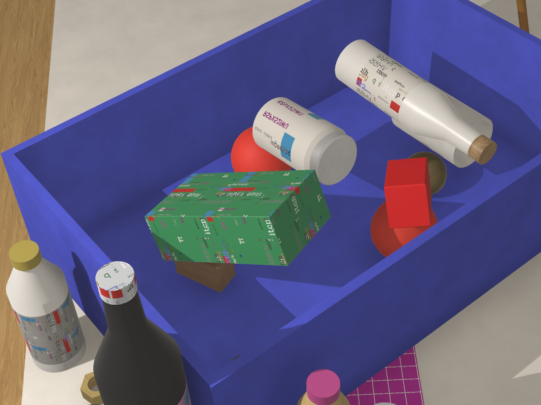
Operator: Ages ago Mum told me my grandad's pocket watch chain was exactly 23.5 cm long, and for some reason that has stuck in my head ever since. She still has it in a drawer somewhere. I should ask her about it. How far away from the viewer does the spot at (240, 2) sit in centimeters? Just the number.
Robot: 151.4
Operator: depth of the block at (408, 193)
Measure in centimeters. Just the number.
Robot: 97.5
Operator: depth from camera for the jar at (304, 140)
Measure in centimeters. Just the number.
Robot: 103.7
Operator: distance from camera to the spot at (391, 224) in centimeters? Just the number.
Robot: 99.7
